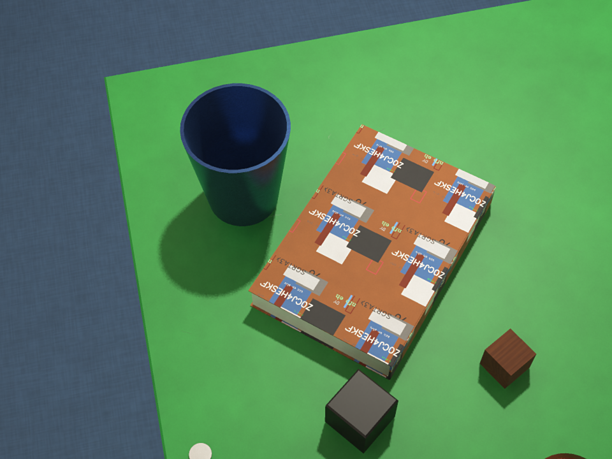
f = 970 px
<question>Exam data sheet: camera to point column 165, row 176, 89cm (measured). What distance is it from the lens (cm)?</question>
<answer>89 centimetres.</answer>
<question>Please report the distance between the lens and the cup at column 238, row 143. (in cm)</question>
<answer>86.3 centimetres.</answer>
